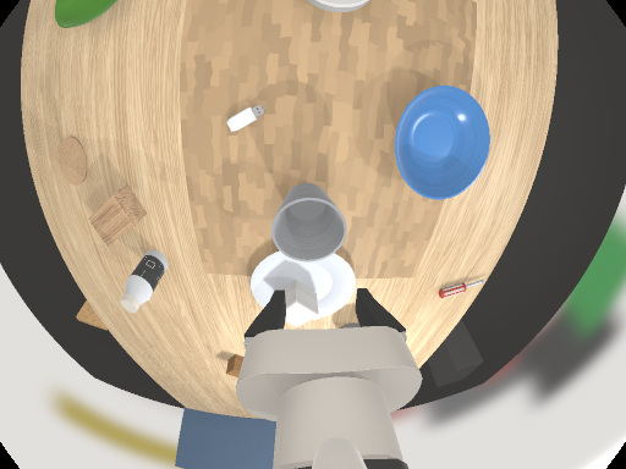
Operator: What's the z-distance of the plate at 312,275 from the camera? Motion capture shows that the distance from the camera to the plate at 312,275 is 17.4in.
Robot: 17.4in
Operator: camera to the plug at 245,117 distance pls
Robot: 10.9in
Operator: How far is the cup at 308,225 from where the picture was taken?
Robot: 14.4in
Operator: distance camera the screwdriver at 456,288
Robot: 19.2in
